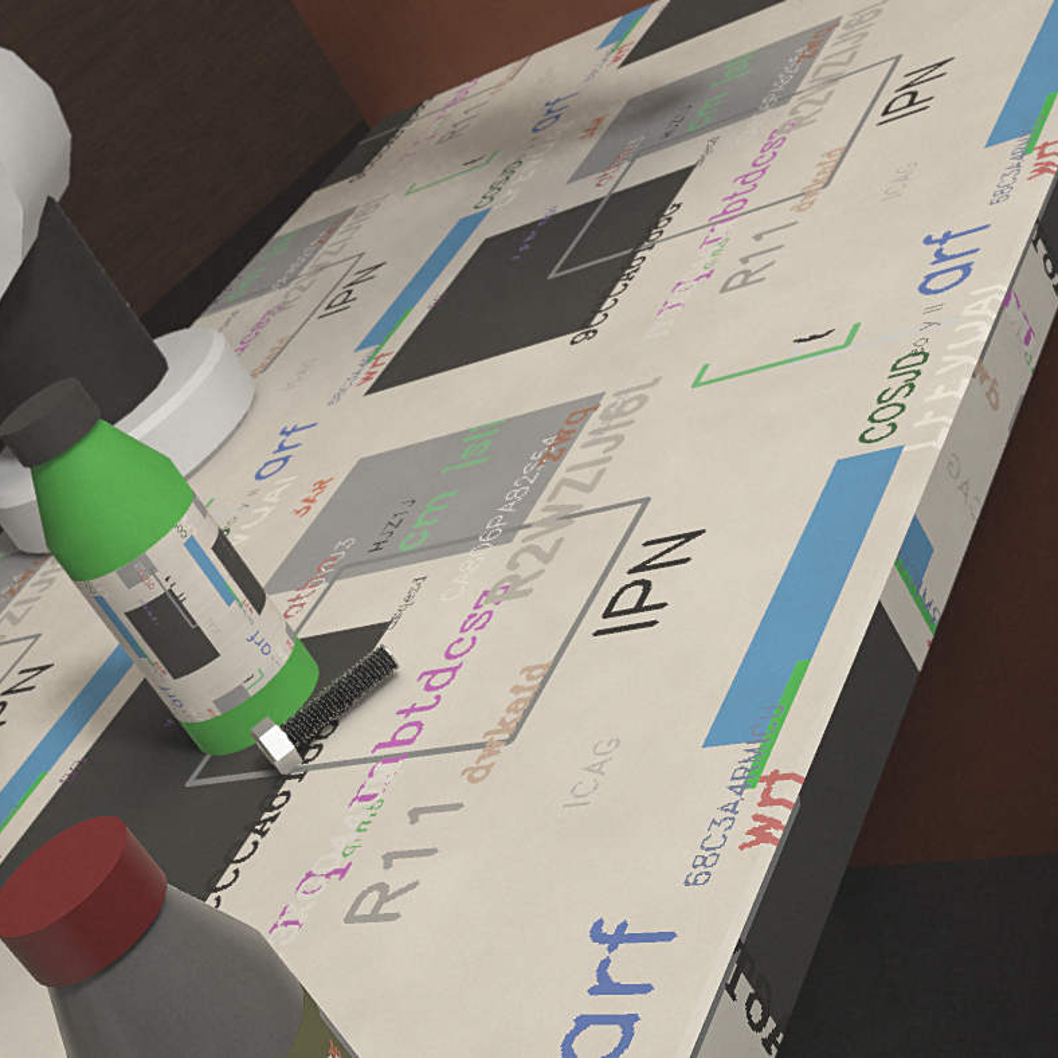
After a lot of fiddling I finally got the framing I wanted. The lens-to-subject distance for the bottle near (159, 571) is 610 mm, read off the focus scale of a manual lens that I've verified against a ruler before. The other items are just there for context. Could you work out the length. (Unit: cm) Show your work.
Distance from the camera = 61.0 cm (from the question)
Edge pixels: (29, 398), (271, 720)
Size in the image = √((271 - 29)² + (720 - 398)²) = 403 px
Focal length ≈ 1910 px
Actual size = distance from the camera × size in the image / focal length = 61.0 × 403 / 1910 = 12.9 cm
